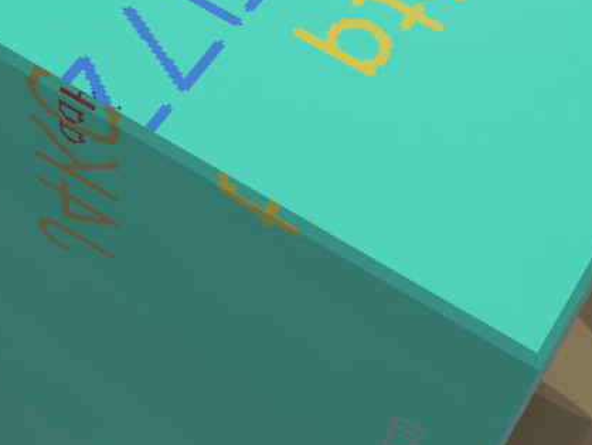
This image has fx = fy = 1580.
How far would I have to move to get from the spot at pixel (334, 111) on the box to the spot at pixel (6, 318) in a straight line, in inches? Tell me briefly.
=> Around 2 inches.
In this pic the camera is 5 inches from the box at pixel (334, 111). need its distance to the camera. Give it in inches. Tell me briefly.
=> Depth: 5 inches.
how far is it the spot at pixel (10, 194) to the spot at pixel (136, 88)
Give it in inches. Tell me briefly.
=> Straight line: 1 inch.
